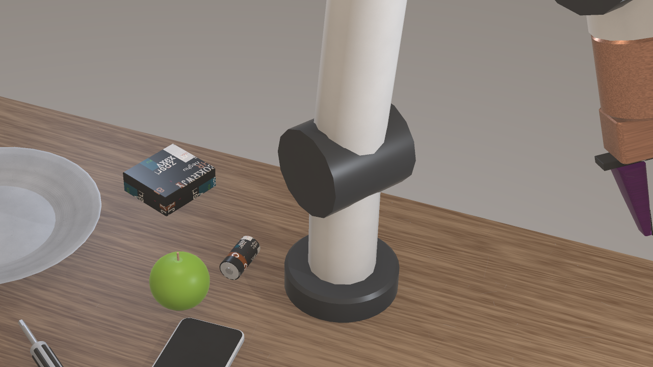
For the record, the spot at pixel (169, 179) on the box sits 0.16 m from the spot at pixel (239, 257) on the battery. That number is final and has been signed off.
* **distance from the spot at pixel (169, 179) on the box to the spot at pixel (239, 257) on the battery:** 0.16 m
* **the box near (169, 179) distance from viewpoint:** 1.45 m
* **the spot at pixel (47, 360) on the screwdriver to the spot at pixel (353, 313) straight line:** 0.31 m
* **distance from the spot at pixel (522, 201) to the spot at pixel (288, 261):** 1.58 m
